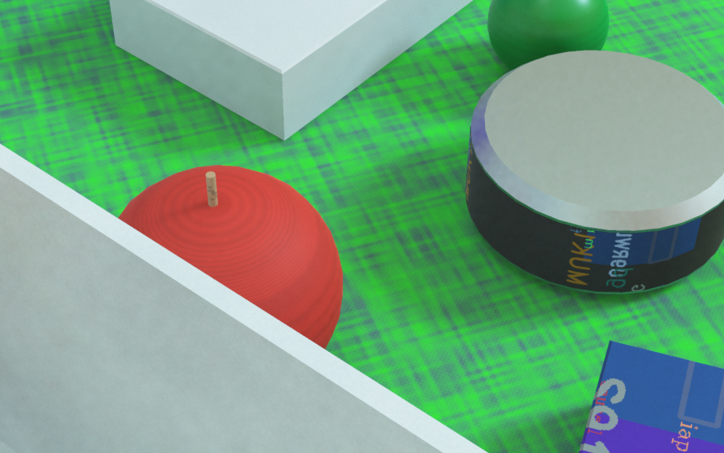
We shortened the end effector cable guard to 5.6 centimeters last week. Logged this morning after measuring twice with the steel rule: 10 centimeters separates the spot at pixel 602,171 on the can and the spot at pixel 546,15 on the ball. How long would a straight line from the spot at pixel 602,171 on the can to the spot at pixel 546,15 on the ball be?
10 centimeters
